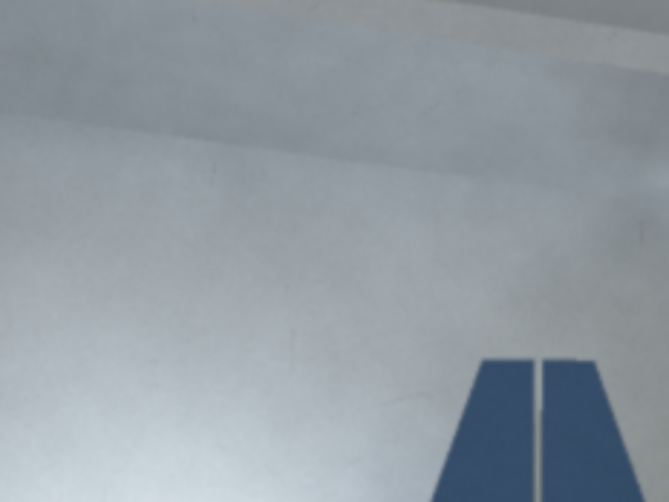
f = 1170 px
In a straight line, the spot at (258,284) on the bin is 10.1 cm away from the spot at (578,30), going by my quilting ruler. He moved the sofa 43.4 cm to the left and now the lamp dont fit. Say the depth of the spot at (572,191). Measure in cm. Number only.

26.4

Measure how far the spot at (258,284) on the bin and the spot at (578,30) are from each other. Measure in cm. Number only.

10.1

